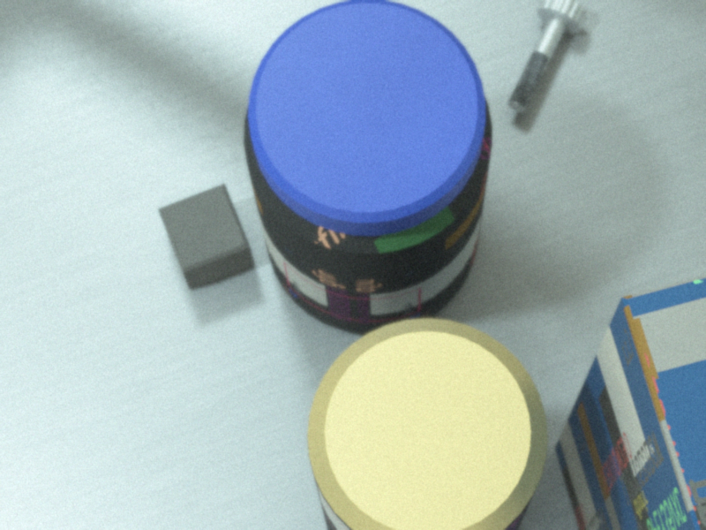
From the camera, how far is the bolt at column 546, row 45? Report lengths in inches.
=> That's 22.8 inches.
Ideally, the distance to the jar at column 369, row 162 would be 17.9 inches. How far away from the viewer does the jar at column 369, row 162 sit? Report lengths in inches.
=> Approximately 18.3 inches.
